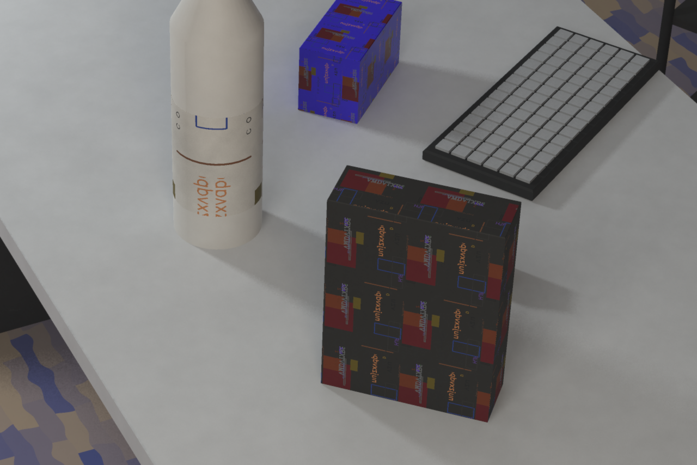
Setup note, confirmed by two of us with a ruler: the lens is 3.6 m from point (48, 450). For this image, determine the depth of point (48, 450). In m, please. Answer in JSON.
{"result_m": 3.6}
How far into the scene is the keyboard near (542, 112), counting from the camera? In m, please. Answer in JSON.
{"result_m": 2.79}
